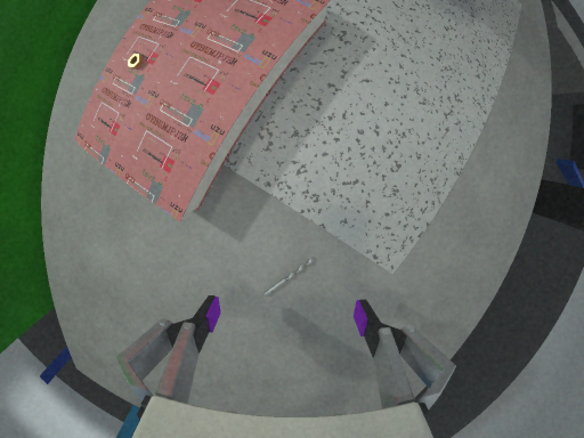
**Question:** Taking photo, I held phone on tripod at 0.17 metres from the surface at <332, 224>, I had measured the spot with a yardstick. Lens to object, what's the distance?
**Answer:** 0.17 metres.

